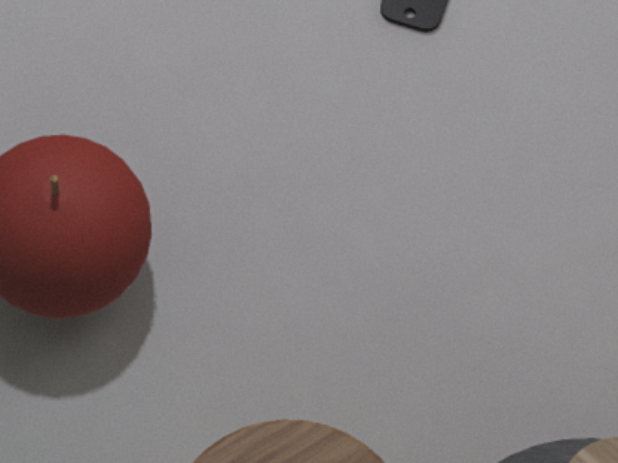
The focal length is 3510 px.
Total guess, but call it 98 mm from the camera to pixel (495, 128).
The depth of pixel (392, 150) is 1214 mm.
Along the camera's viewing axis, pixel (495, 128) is 1218 mm out.
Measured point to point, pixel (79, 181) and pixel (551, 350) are 171 mm apart.
